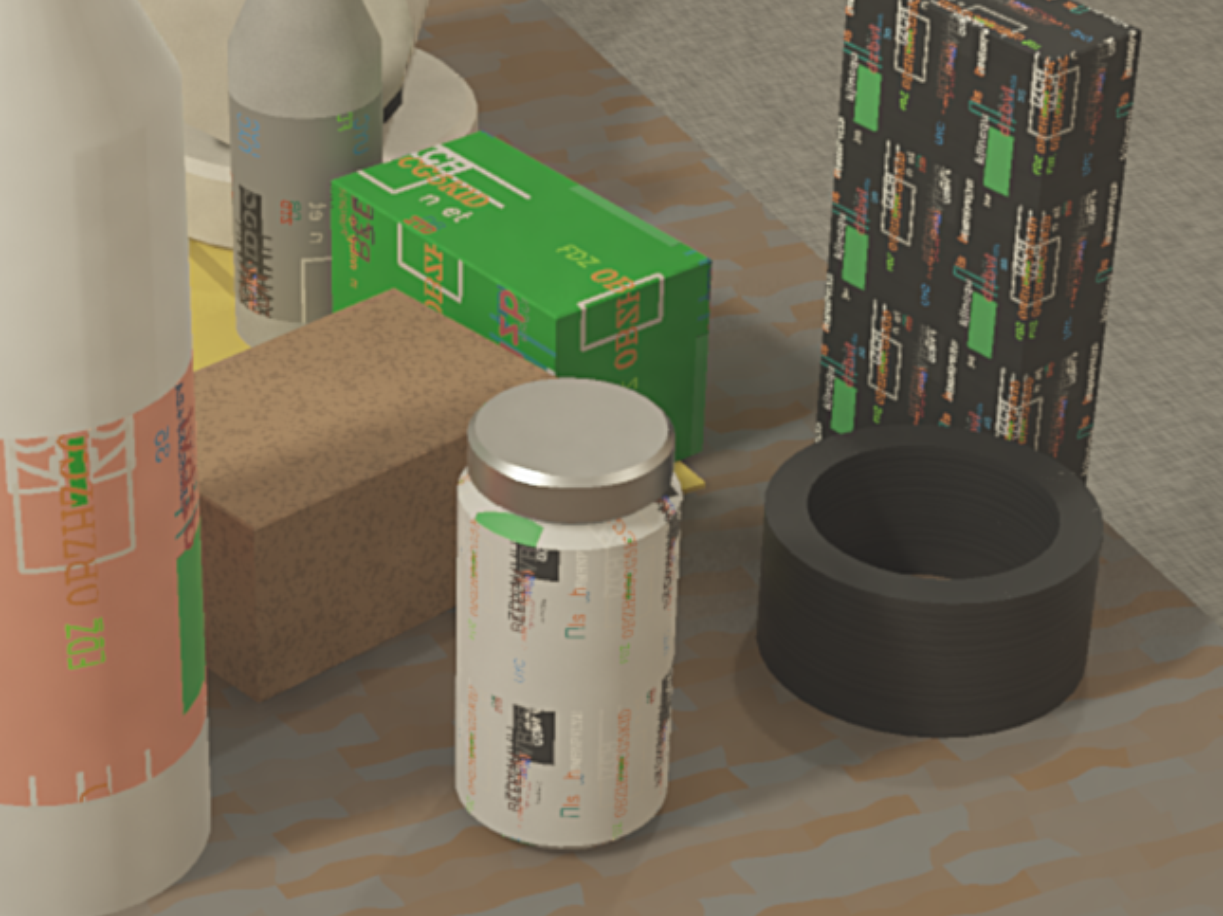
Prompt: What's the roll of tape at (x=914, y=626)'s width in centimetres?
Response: 9.8 cm

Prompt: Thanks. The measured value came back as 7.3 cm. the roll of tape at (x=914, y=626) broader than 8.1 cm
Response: no

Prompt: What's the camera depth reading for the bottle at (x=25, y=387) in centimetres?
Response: 62.3 cm

